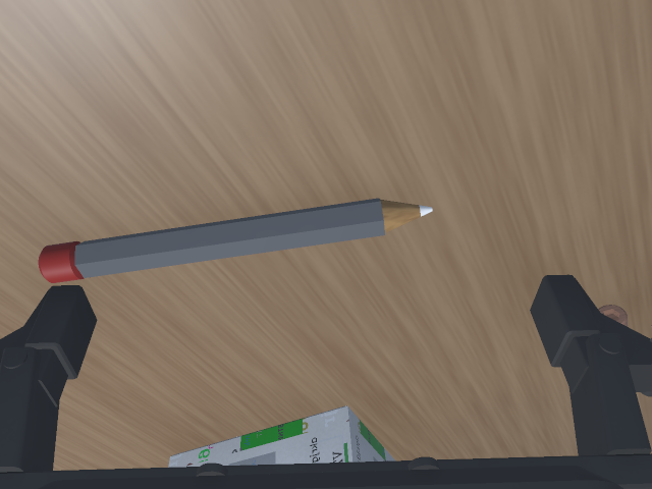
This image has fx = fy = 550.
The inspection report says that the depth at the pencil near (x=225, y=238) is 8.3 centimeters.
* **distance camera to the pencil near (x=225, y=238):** 8.3 centimeters
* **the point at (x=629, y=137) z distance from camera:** 8 centimeters
